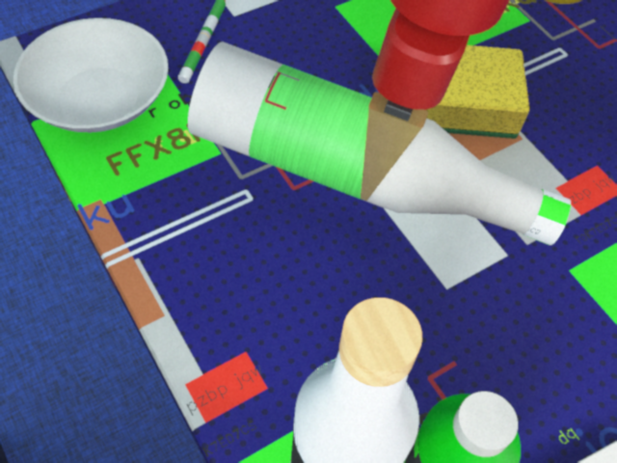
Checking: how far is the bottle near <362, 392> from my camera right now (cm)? 29.2 centimetres
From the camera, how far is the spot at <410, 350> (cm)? 27.4 centimetres
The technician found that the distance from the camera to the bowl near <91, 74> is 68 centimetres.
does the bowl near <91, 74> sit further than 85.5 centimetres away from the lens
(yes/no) no
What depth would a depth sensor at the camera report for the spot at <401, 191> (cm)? 45.1 centimetres
